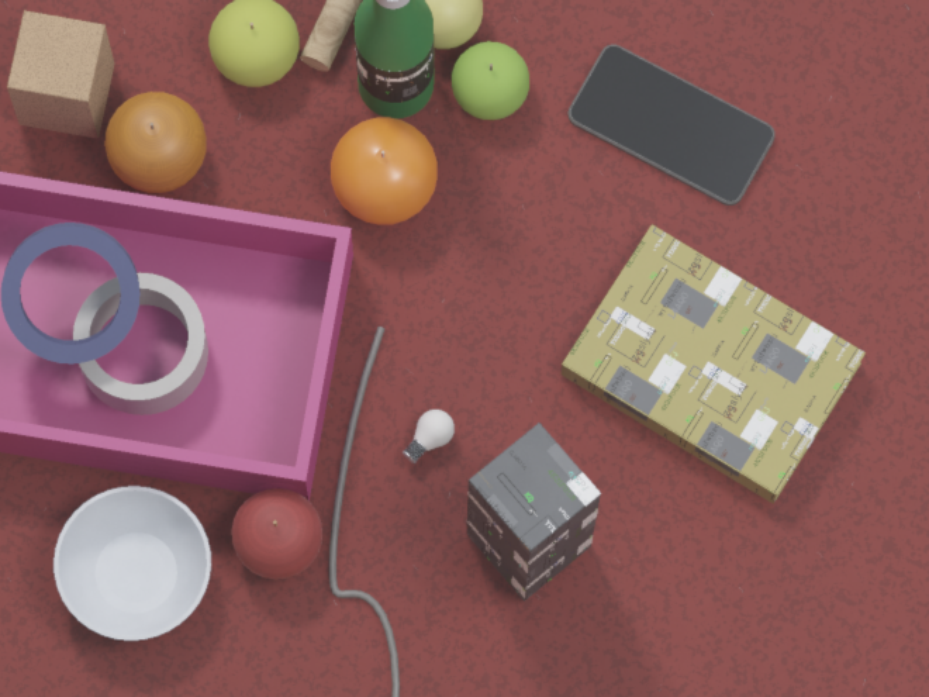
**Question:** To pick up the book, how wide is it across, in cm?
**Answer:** 14 centimeters

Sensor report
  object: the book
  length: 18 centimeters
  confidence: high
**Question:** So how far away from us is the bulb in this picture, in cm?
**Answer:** 280 centimeters

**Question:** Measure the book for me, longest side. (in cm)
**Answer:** 18 centimeters

